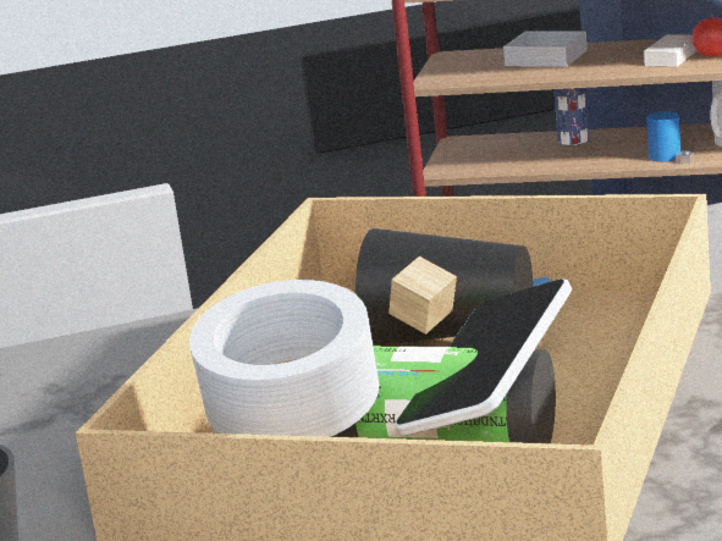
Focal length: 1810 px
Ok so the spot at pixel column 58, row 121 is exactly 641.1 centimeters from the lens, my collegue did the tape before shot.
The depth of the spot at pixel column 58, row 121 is 641.1 centimeters.
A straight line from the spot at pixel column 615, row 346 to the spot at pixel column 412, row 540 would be 39.6 centimeters long.
